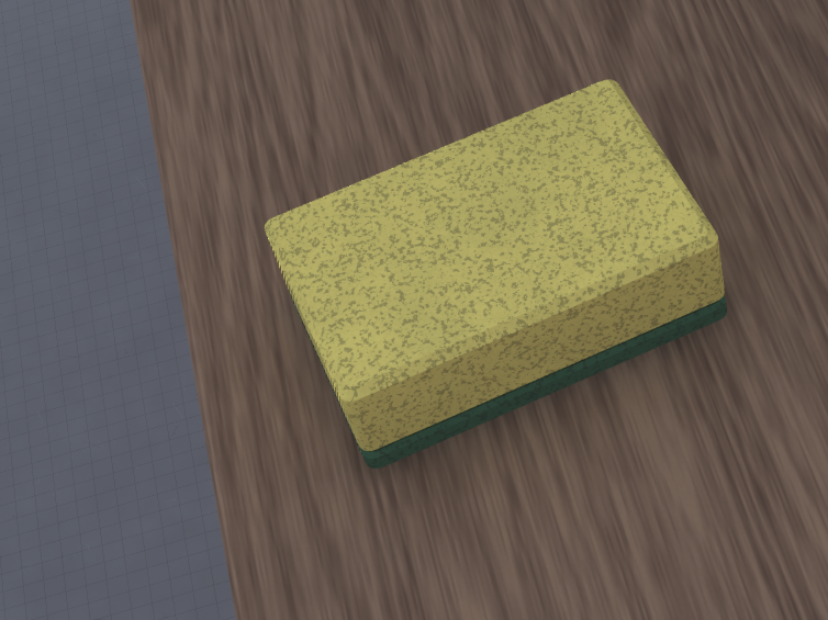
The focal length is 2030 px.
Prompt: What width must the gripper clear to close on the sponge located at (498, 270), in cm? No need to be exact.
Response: 6

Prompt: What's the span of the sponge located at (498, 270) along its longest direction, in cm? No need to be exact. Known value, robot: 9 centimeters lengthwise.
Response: 9

